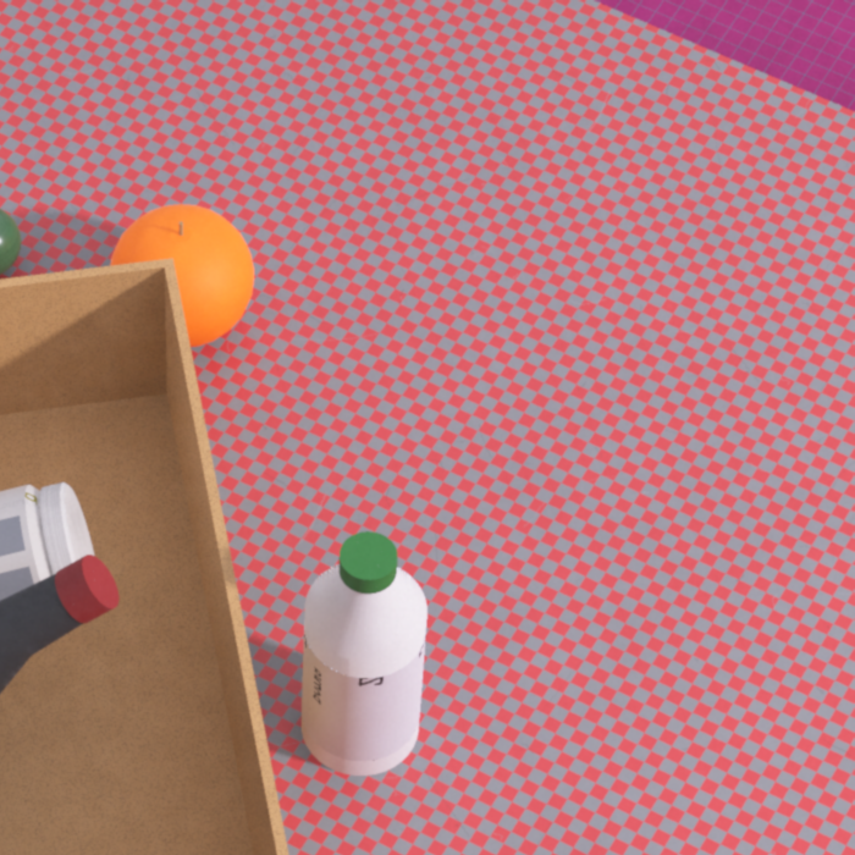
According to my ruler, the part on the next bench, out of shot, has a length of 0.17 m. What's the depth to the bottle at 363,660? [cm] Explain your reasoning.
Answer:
True span: about 6.3 cm
Endpoints: (303, 651), (422, 655)
Span in pixels = sqrt((422 - 303)^2 + (655 - 651)^2) = 119 px
Focal length: about 3960 px
Depth = focal length * true span / span in pixels = 3960 * 6.3 / 119 = 209.6 cm
